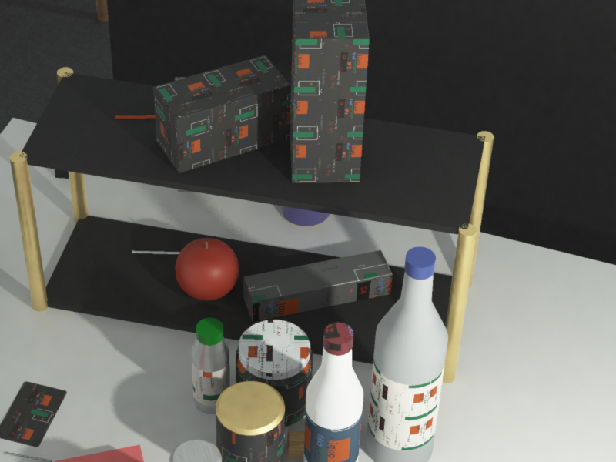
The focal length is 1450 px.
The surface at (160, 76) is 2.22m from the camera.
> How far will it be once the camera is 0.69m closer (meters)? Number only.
1.53
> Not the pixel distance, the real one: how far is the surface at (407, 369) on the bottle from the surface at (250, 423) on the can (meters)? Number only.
0.16
